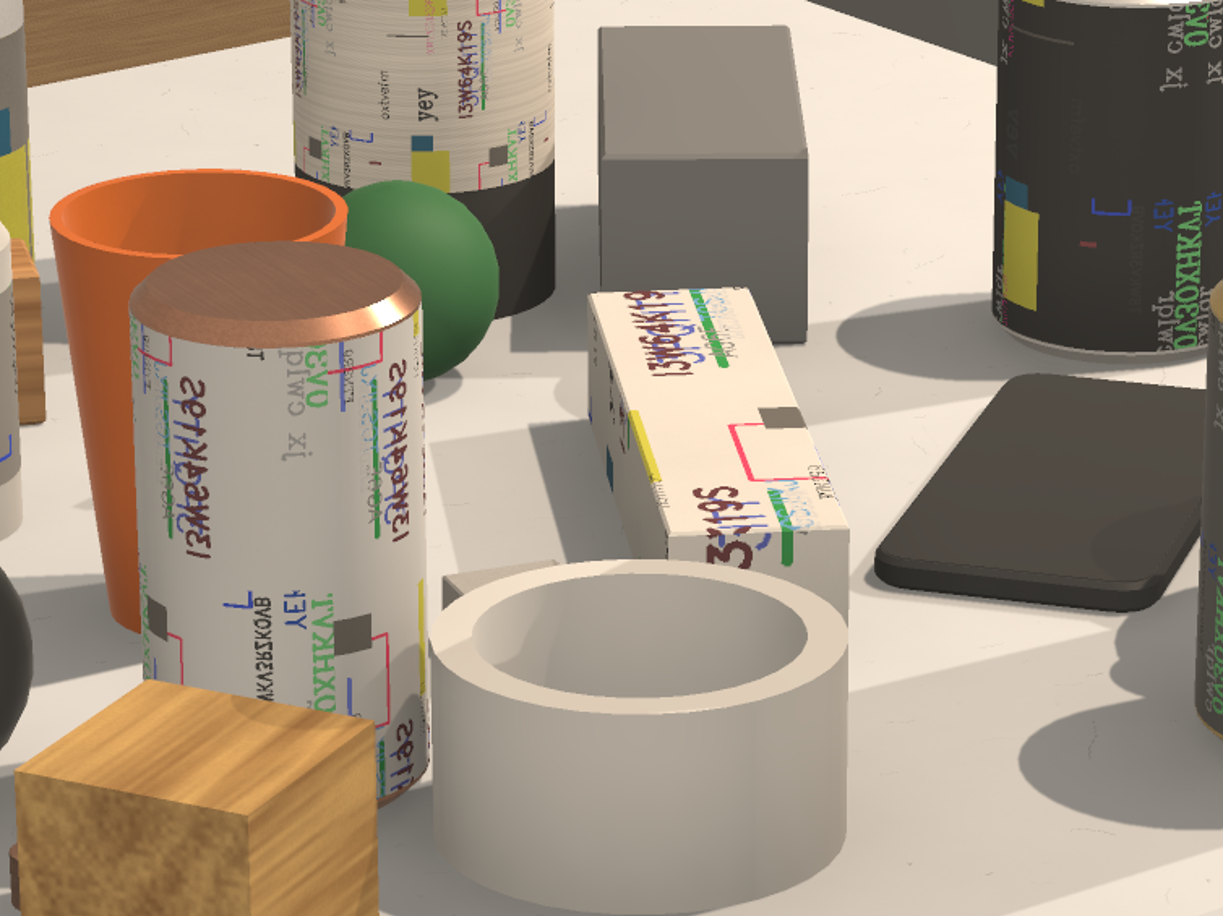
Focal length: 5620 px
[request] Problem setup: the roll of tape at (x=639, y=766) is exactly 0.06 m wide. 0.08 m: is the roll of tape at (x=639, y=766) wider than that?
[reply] No
